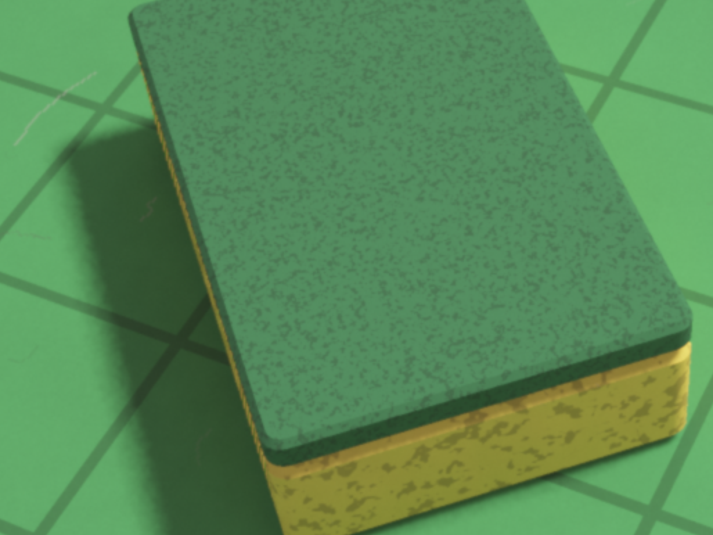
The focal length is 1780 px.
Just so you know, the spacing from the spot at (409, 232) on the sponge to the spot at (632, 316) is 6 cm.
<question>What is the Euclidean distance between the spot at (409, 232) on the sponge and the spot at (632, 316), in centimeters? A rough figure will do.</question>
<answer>6 cm</answer>
